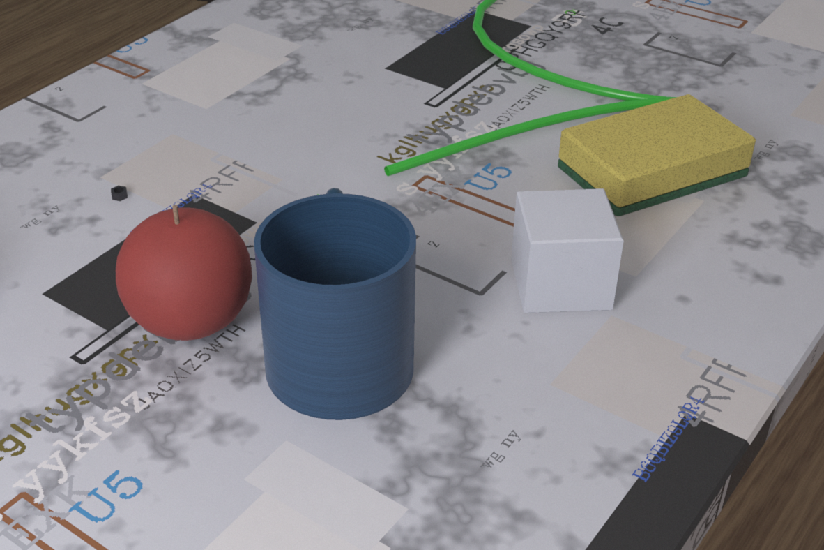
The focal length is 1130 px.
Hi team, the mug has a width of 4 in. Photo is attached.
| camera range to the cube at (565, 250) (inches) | 32 |
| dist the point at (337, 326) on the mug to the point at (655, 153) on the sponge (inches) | 15 |
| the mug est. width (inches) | 4 |
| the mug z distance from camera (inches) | 28 |
